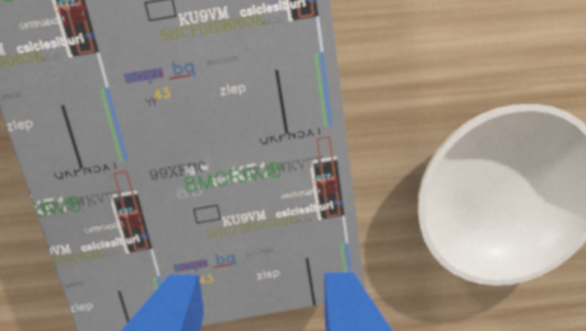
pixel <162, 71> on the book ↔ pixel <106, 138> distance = 0.036 m
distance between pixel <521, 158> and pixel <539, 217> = 0.034 m
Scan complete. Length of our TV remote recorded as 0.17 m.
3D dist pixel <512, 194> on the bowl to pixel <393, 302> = 0.087 m
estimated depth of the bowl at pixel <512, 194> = 0.256 m
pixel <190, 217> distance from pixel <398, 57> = 0.121 m
